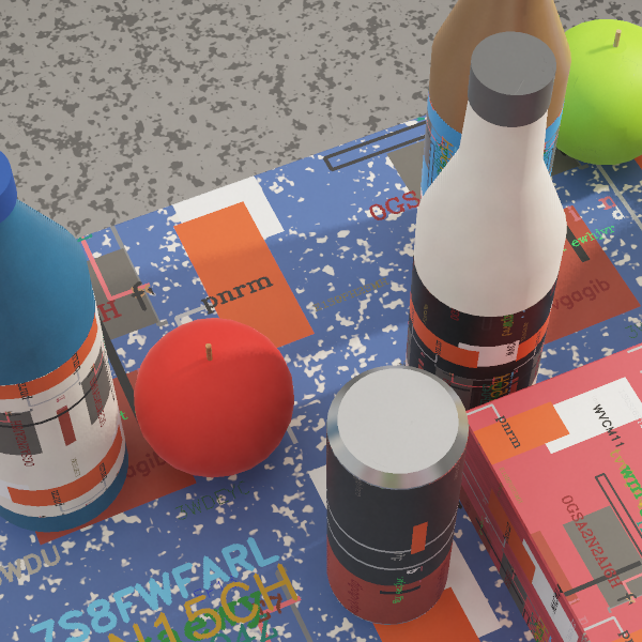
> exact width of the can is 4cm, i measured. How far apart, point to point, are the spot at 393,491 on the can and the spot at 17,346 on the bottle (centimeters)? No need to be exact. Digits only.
12
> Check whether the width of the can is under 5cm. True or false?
True
